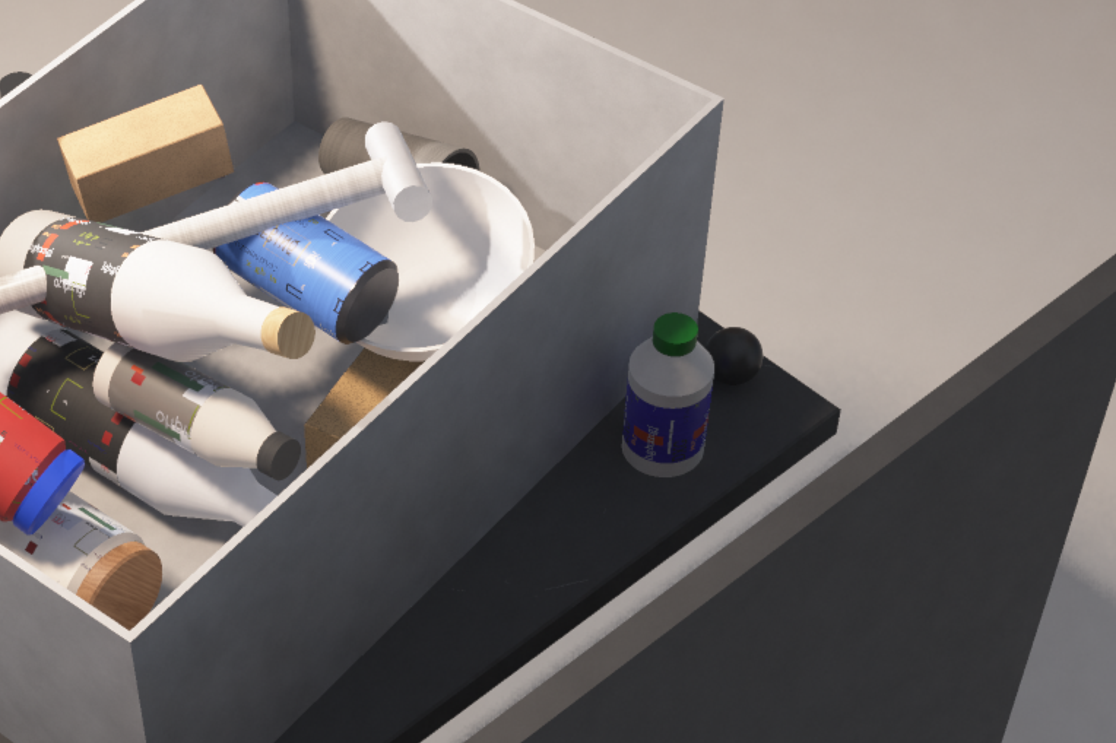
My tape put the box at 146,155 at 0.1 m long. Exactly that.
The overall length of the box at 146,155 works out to 0.1 m.
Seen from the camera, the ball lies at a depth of 1.5 m.
